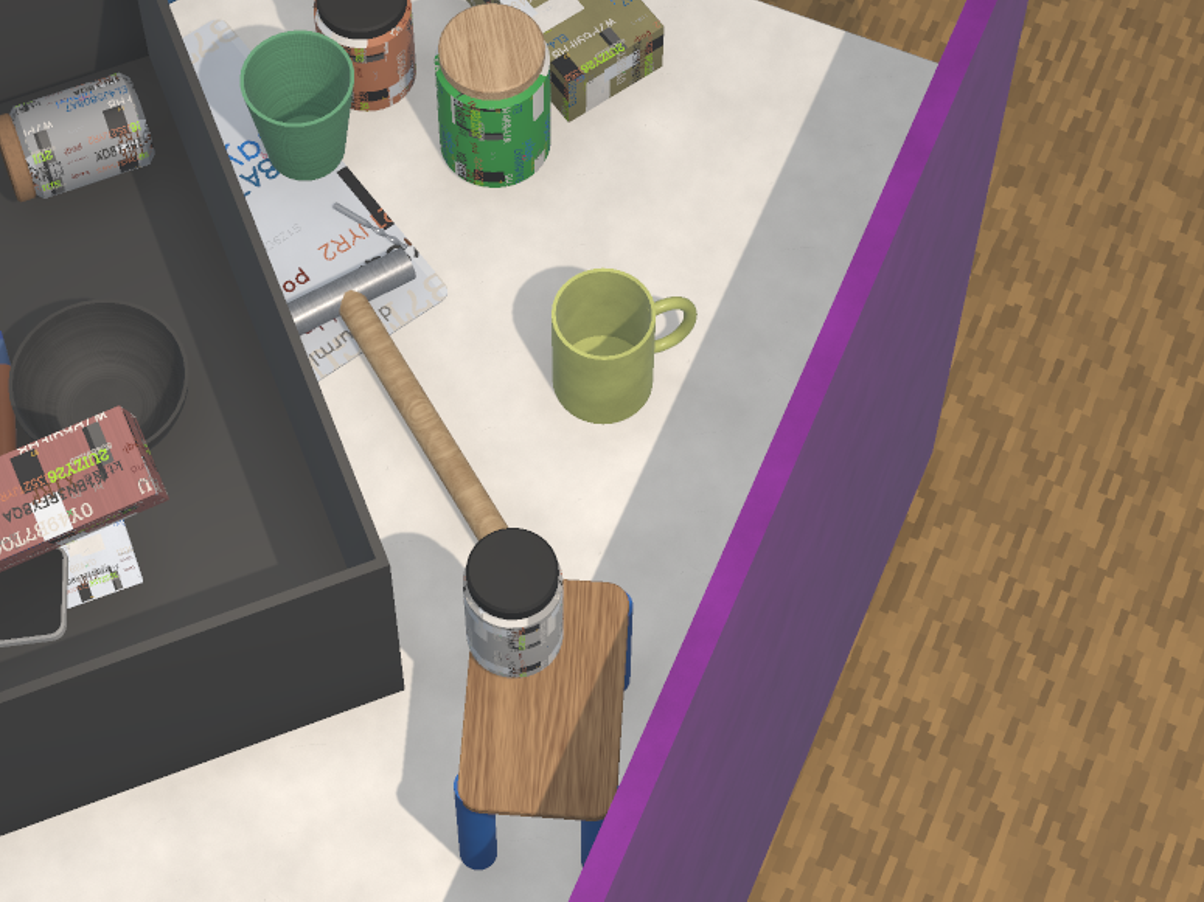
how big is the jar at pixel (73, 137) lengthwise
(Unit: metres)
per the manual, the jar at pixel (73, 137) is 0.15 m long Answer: It's 0.15 m, as stated.
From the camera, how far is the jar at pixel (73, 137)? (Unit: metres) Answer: 3.31 m.
